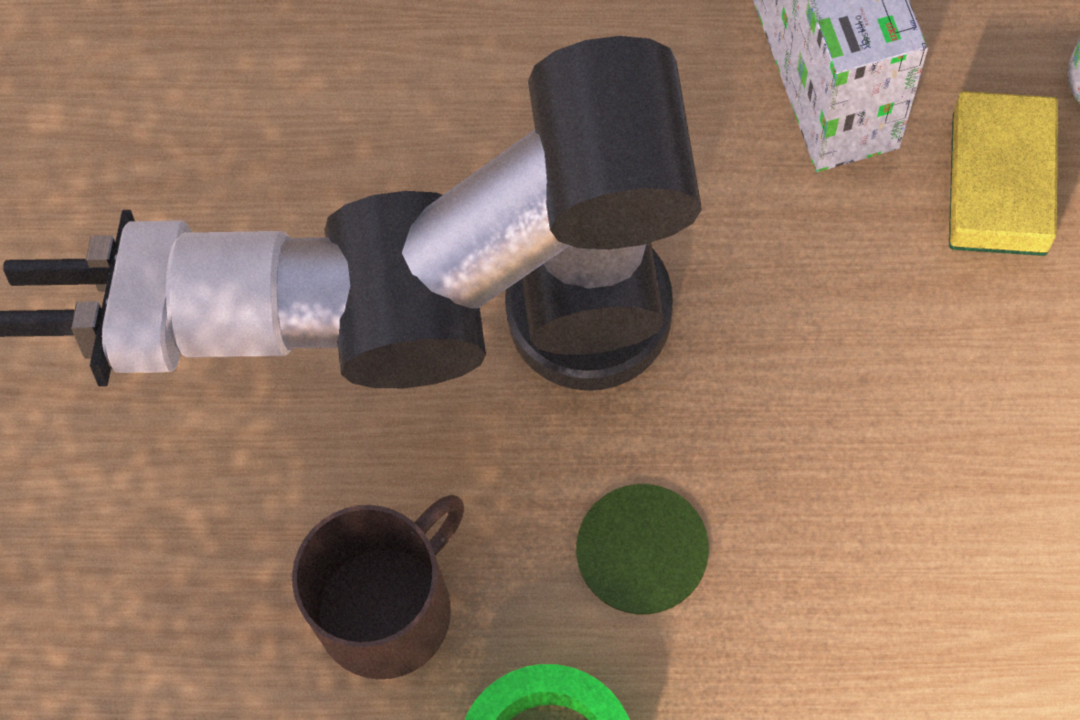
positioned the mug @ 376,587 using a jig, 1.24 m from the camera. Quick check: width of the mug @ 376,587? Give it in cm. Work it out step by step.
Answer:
Depth = 124.0 cm (your figure)
Opposite edges: (292, 571), (447, 591)
Apparent span = √((447 − 292)² + (591 − 571)²) = 156 px
Focal length ≈ 2210 px
Actual span = depth × apparent span ÷ focal length = 124.0 × 156 ÷ 2210 = 8.8 cm
